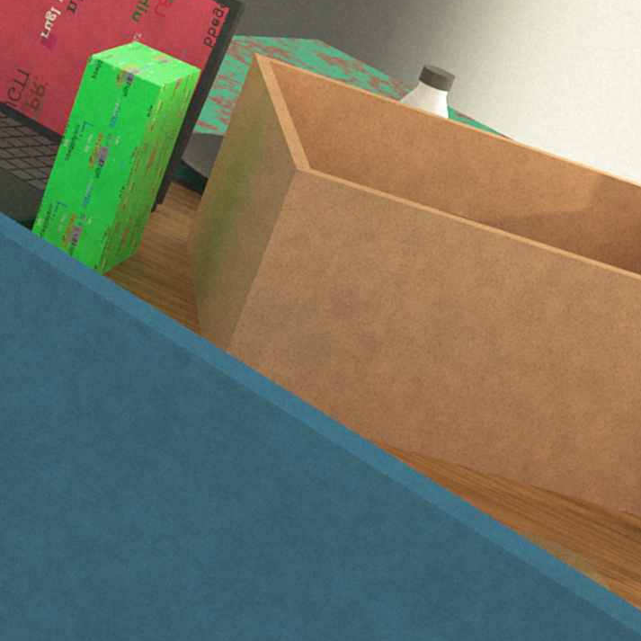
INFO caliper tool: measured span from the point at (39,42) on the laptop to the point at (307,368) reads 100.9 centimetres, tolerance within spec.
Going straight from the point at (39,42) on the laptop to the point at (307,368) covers 100.9 centimetres.
